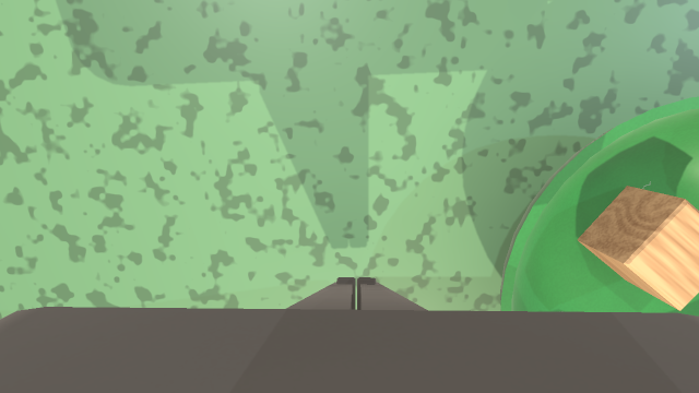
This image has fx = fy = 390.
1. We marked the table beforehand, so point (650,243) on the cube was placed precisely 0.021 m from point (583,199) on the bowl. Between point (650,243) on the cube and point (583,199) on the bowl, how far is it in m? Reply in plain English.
I get 0.021 m.
